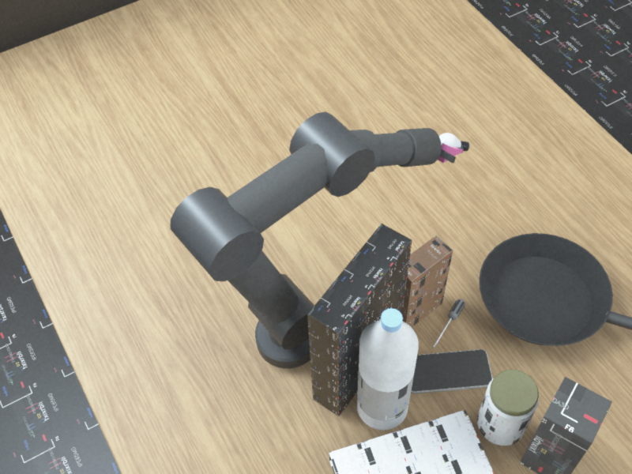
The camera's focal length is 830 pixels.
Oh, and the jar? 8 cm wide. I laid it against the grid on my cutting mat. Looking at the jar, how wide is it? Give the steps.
True size = 8.0 cm (as stated)
So the width is 8.0 cm.
